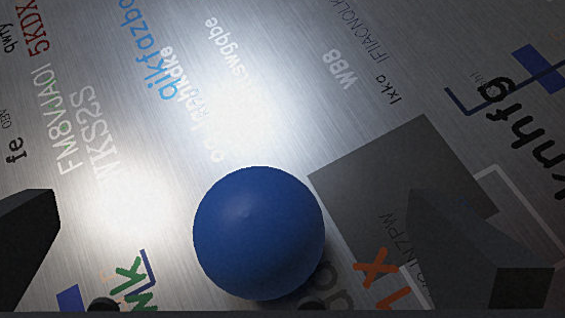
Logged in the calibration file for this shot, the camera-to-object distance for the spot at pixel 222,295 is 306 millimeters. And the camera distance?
306 millimeters from the camera.

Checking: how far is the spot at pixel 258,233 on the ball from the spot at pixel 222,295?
Straight line: 94 millimeters.

